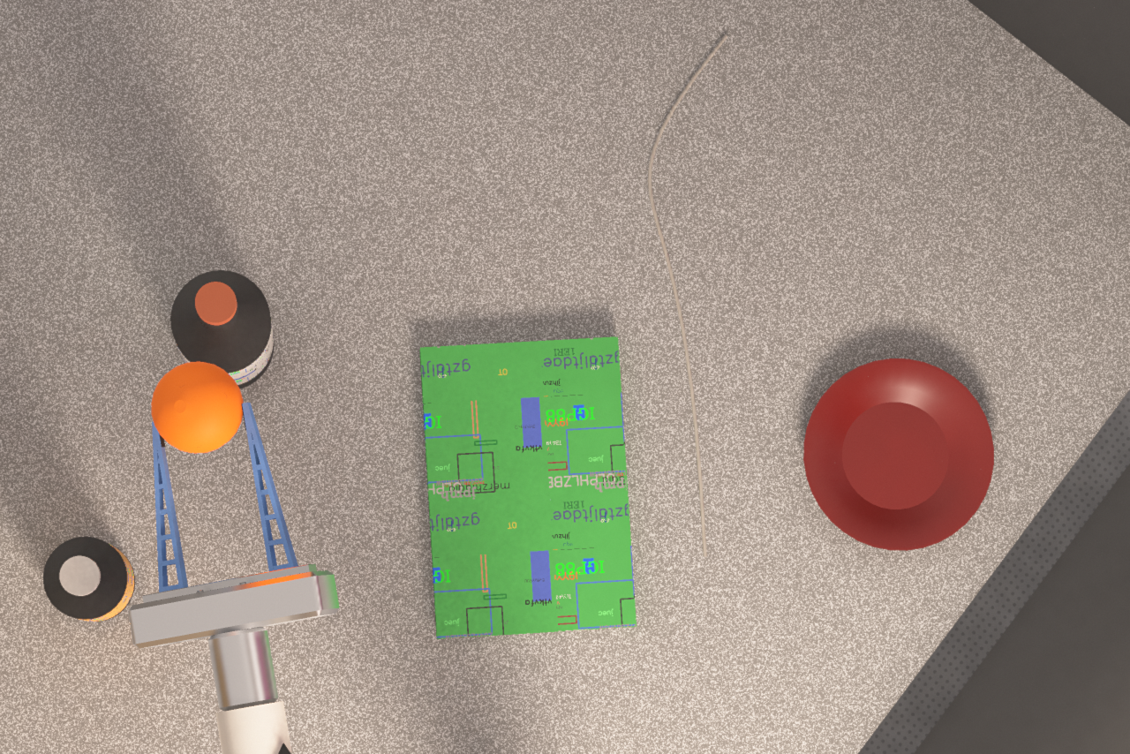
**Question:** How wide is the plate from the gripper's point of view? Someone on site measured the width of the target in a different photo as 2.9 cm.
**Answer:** 16 cm

